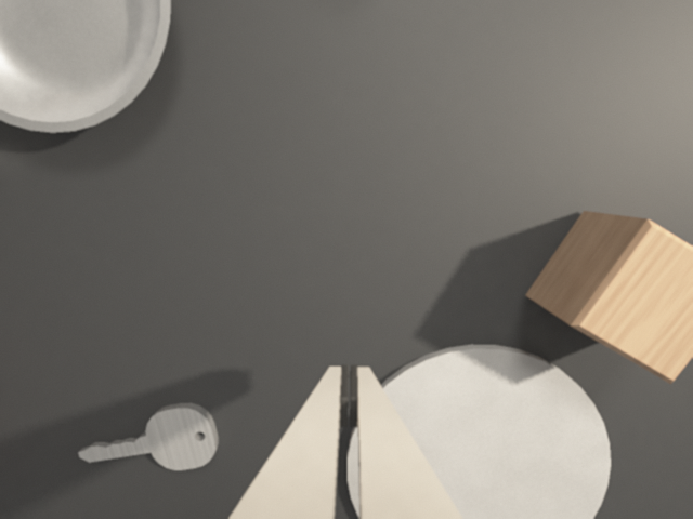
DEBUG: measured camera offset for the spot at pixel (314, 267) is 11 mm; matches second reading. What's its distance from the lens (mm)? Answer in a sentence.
That 11 mm doesn't fit this picture. I'd estimate 154 mm.
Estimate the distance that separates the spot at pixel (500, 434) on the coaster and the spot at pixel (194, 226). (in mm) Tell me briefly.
Around 138 mm, point to point.
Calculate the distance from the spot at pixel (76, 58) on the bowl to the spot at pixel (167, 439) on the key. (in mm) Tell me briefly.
Somewhere around 140 mm.
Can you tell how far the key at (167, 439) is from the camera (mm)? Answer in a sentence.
Its depth is about 164 mm.
